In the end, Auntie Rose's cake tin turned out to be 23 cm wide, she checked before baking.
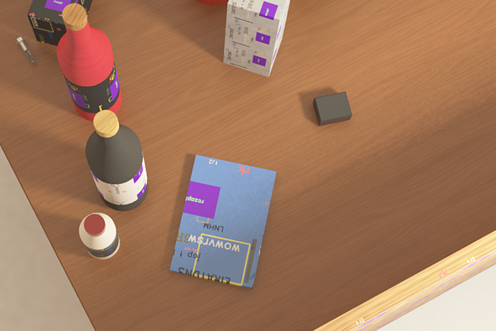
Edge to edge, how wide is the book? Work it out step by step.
Distance ≈ 143.3 cm
Edges: (183, 212), (264, 230)
Size in the image = sqrt((264 - 183)^2 + (230 - 212)^2) = 83 px
Focal length ≈ 950 px
Physical size = distance * size in the image / focal length = 143.3 * 83 / 950 = 12.5 cm
